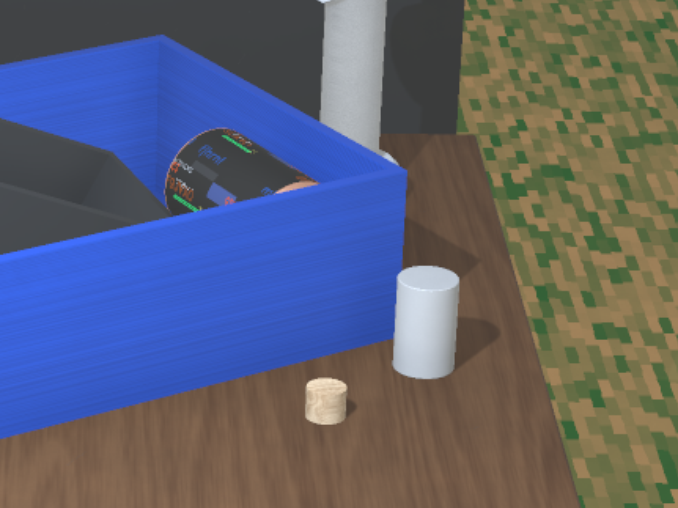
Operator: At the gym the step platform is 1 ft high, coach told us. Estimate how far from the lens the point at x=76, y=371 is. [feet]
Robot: around 6.7 ft
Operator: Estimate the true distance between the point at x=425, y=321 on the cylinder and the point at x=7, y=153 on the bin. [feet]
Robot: around 1.1 ft
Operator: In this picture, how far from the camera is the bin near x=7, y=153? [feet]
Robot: around 7.3 ft
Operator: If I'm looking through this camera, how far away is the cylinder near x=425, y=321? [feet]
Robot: around 6.9 ft
